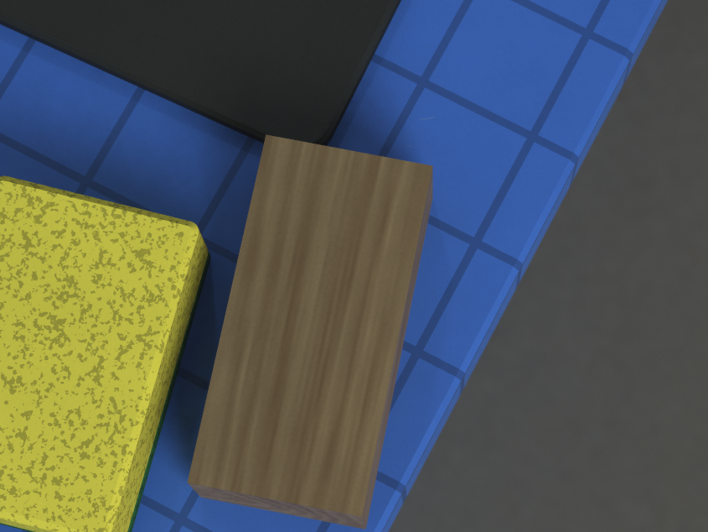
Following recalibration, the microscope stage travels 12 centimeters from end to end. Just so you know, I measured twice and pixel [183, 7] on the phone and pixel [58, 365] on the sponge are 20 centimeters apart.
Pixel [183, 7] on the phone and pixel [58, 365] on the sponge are 20 centimeters apart.
